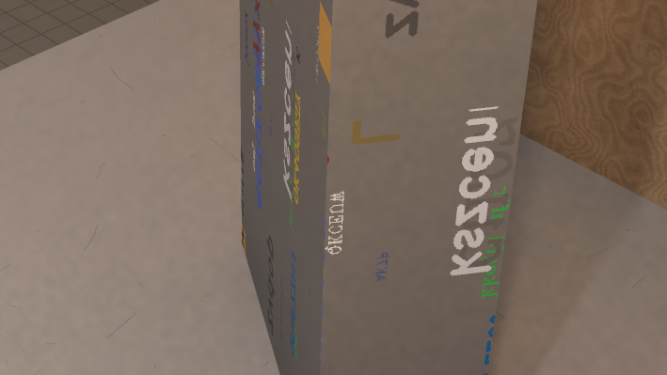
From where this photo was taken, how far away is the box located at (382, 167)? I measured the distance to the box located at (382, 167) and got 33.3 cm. 33.3 cm
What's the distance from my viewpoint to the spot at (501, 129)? 33.4 cm
